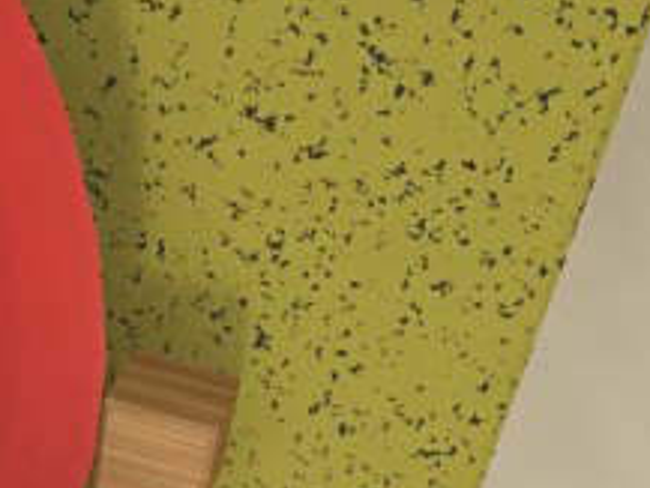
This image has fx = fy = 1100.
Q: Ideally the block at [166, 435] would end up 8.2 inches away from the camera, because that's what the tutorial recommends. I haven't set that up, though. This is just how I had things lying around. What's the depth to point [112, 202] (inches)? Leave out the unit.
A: 7.3
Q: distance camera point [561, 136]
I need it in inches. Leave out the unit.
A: 6.7
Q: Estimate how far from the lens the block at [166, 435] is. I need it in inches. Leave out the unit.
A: 7
